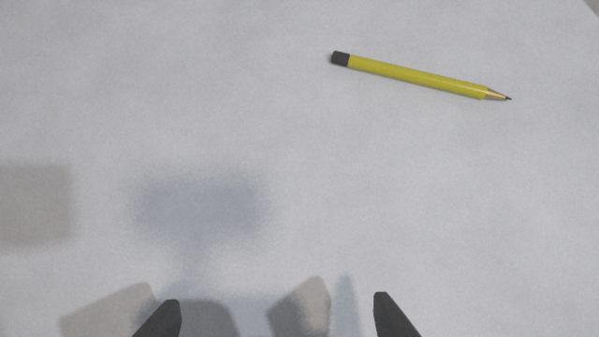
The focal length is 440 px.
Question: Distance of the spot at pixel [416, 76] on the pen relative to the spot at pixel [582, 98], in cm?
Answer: 10.4

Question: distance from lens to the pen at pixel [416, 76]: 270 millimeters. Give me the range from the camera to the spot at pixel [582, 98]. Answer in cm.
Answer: 27

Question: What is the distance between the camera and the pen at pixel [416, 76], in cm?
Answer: 27

